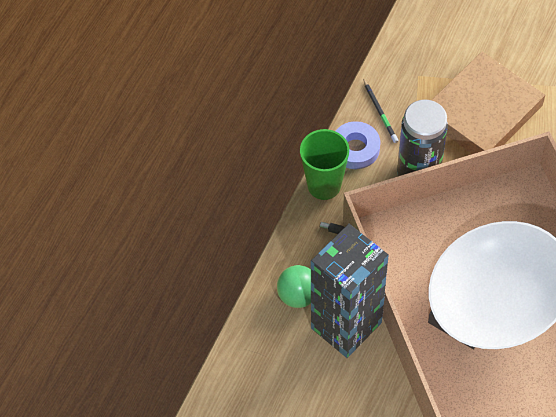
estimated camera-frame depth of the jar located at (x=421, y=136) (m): 1.82
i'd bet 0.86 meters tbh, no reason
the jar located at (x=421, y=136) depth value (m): 1.82
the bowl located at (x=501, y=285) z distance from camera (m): 1.8
